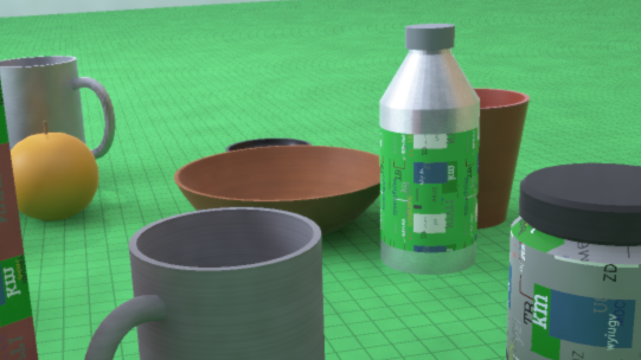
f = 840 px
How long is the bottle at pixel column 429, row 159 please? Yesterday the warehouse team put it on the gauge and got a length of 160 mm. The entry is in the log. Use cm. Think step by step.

Real size = 16.0 cm (as stated)
Answer: 16.0 cm
